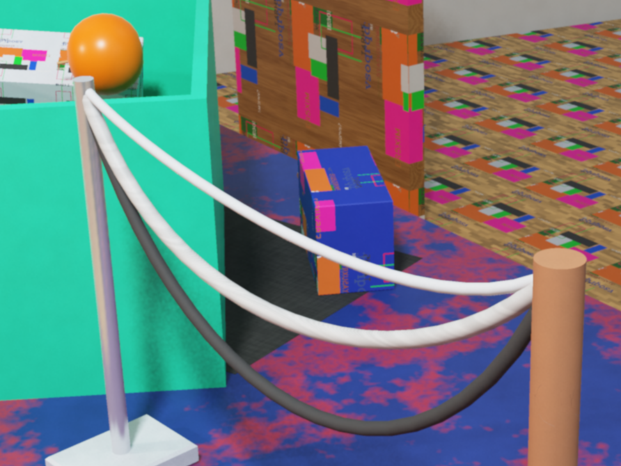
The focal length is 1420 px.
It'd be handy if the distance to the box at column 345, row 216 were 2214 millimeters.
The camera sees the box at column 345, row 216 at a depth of 1149 millimeters.
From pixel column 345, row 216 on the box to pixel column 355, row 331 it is 454 millimeters.
